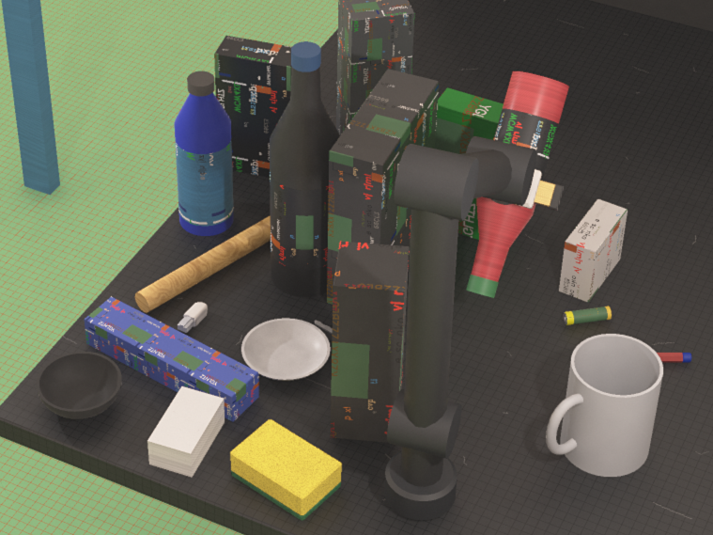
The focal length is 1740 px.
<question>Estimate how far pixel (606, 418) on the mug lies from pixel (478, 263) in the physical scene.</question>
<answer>0.22 metres.</answer>
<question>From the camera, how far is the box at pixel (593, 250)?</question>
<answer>1.88 metres.</answer>
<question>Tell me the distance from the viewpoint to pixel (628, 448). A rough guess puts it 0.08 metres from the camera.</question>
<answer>1.71 metres.</answer>
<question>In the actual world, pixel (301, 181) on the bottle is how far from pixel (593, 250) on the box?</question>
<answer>0.32 metres.</answer>
